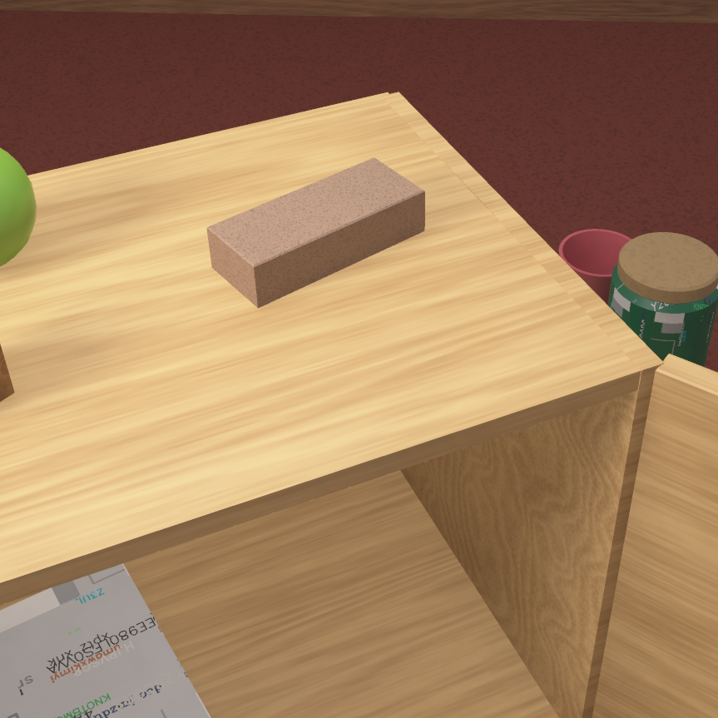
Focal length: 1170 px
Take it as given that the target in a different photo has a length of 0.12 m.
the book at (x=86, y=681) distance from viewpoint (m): 0.739
